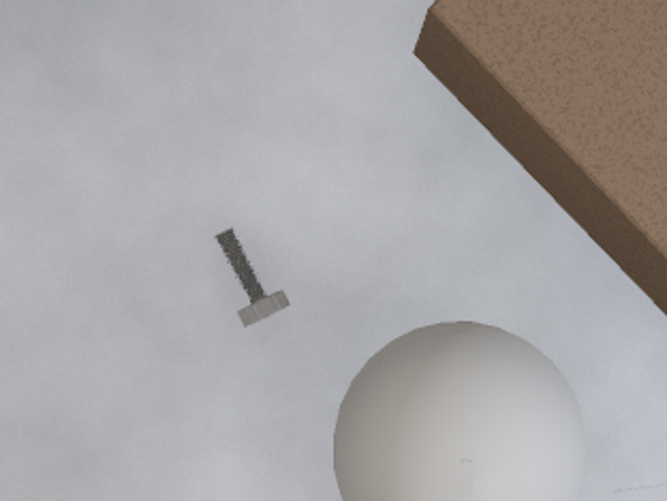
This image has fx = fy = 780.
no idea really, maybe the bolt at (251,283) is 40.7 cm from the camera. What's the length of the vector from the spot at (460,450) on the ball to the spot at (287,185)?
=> ~10 cm
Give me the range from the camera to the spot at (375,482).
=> ~17.8 cm
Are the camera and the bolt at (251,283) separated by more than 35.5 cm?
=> no
